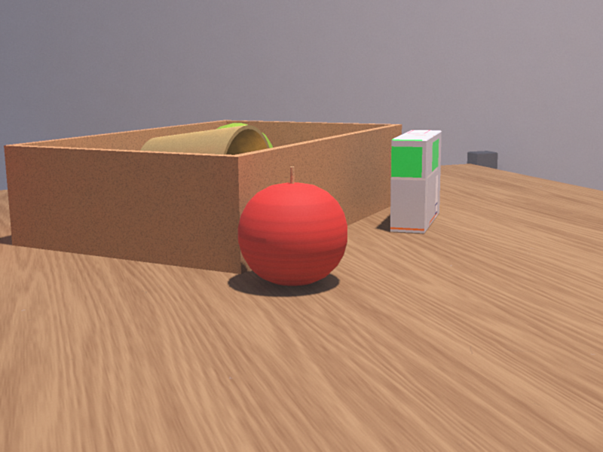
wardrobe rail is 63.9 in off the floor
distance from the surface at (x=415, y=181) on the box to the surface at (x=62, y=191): 10.3 in.
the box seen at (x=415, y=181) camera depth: 23.6 in.
